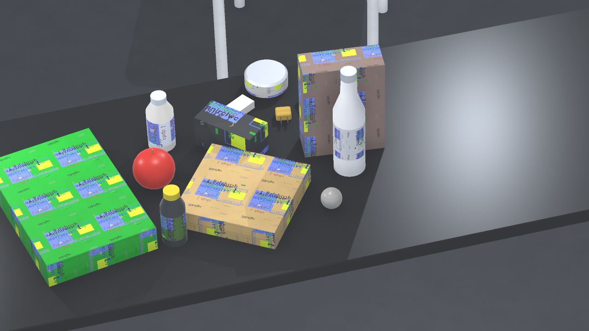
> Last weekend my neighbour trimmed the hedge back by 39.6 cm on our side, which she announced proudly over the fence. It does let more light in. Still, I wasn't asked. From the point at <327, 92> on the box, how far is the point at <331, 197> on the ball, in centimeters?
20
